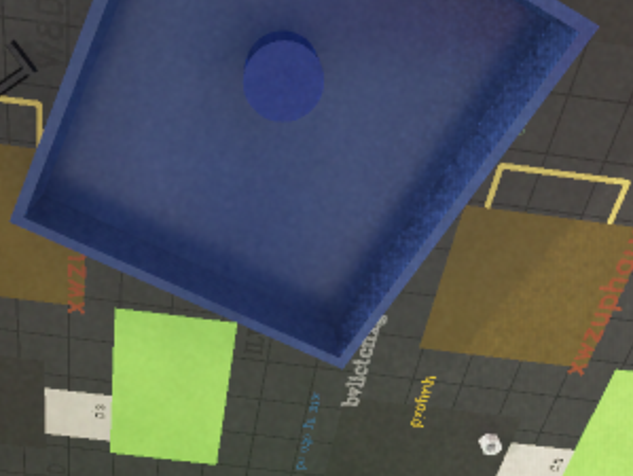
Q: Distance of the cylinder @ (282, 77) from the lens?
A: The camera is 29.2 centimeters from the cylinder @ (282, 77).
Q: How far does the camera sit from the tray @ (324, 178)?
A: 35 centimeters, roughly.
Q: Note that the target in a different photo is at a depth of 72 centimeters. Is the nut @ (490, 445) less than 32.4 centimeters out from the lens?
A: no
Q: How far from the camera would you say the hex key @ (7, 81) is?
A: 30.7 centimeters from the camera.
